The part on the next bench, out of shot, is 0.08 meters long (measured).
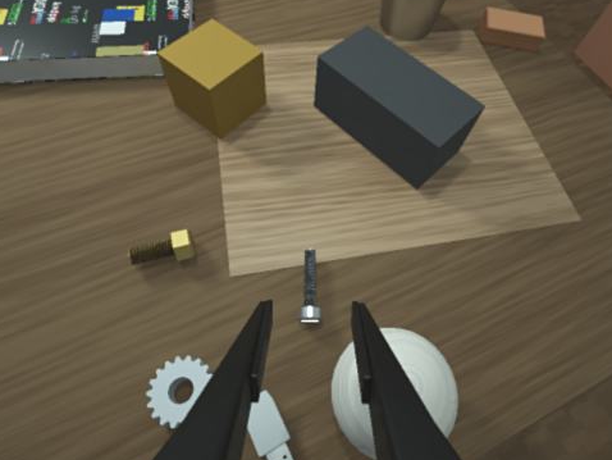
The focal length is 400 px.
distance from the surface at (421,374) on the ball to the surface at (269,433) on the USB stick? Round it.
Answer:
It comes to 0.09 meters.
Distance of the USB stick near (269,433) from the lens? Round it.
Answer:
I'd say 0.22 meters.
